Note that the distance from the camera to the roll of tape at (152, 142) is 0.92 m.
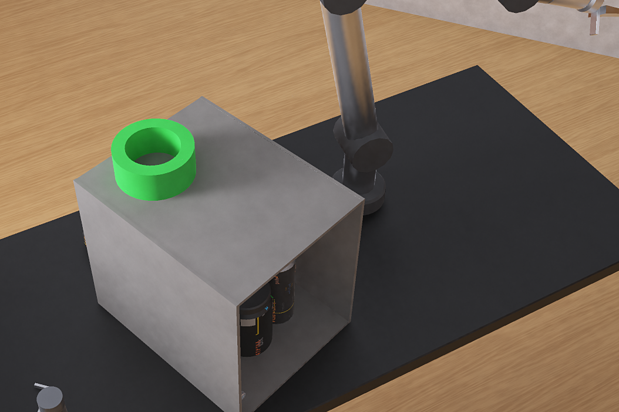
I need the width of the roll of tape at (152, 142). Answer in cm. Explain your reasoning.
Depth = 92.0 cm (as stated)
Edges: (113, 166), (195, 153)
Size in pixels = sqrt((195 - 113)^2 + (166 - 153)^2) = 83 px
Focal length: about 920 px
Real size = depth * size in pixels / focal length = 92.0 * 83 / 920 = 8.3 cm
